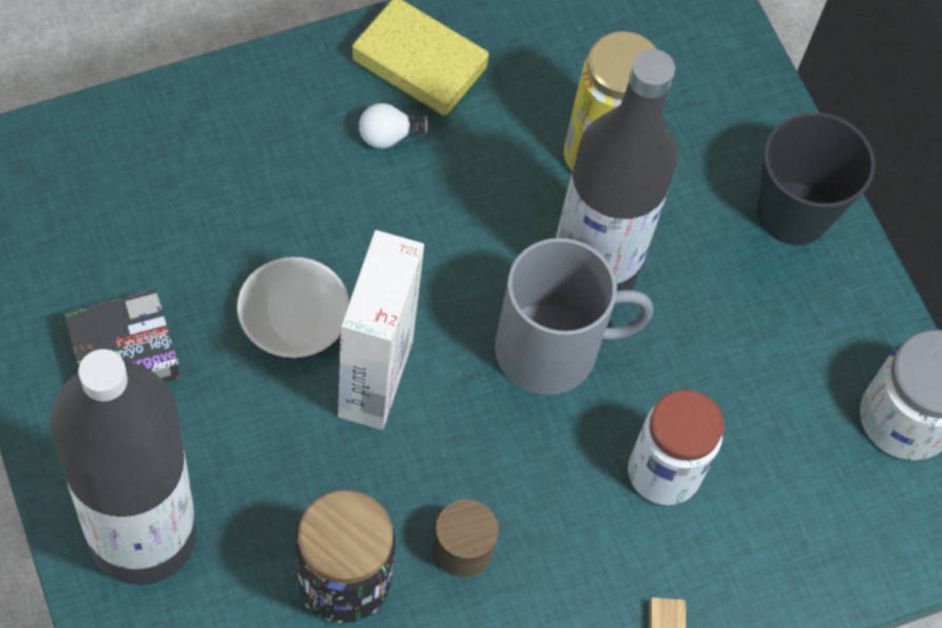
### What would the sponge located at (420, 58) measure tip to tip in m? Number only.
0.11

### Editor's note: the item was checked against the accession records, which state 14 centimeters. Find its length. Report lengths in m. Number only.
0.14

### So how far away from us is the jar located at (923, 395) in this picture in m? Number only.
1.84

